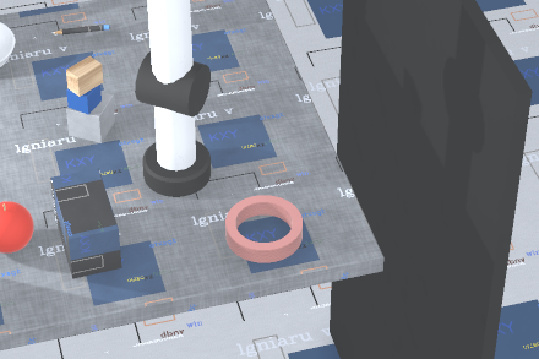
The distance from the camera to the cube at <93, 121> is 7.3ft.
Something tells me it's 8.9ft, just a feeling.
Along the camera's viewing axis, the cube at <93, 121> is 7.3ft out.
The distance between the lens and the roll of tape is 6.8ft.
